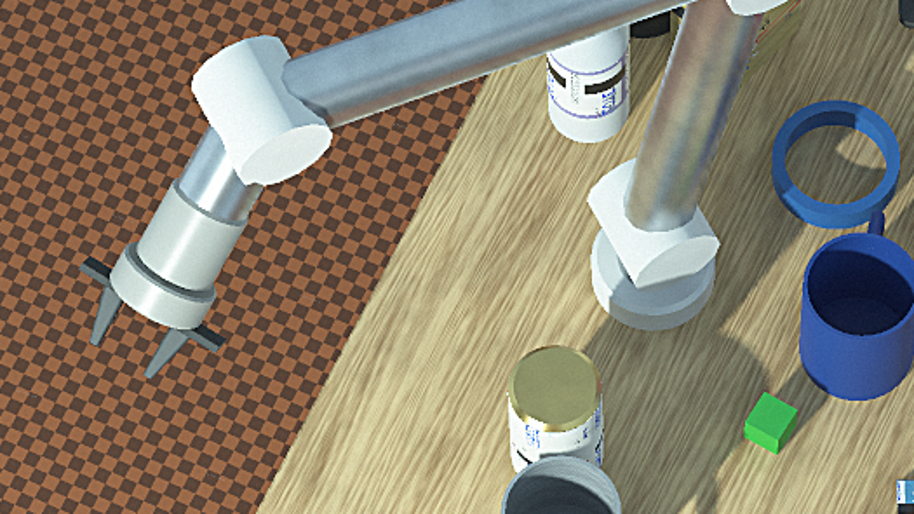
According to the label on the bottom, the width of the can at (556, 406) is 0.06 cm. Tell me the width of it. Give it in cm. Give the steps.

0.06 cm can't be right, so I'll go by the picture.
Distance: about 390.5 cm
Opposite edges: (508, 409), (601, 406)
Size in pixels = sqrt((601 - 508)^2 + (409 - 406)^2) = 93 px
Focal length: about 5620 px
Real size = distance * size in pixels / focal length = 390.5 * 93 / 5620 = 6.5 cm
